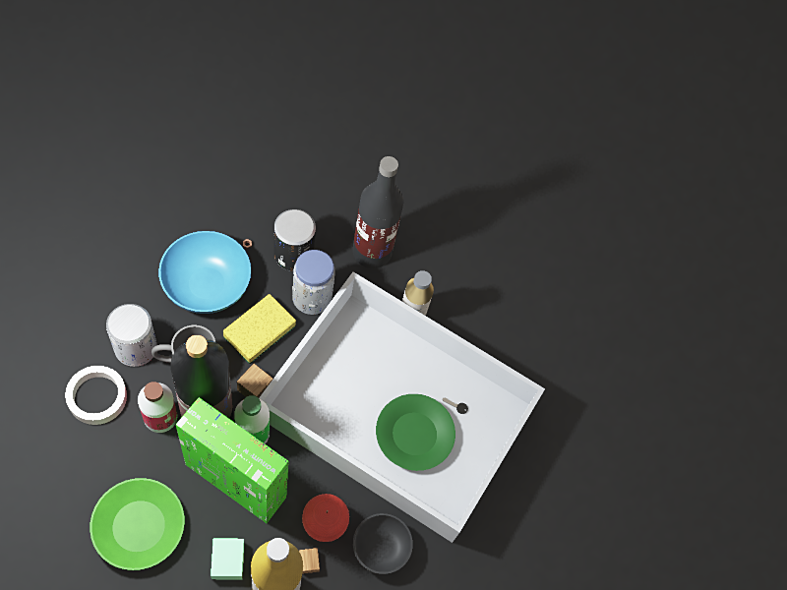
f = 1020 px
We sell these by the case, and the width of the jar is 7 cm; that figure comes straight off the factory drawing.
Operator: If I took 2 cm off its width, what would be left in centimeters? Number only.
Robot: 5
